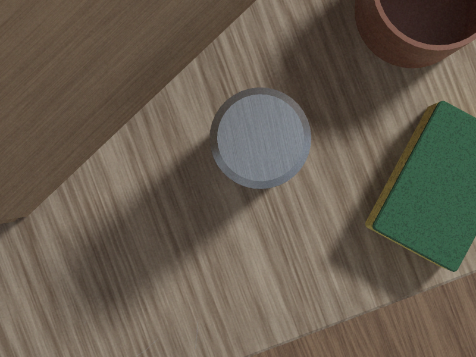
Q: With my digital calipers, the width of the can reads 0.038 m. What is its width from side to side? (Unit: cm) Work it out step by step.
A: Physical span ≈ 3.8 cm (from the question)
There's nothing to calculate: the width is 3.8 cm.
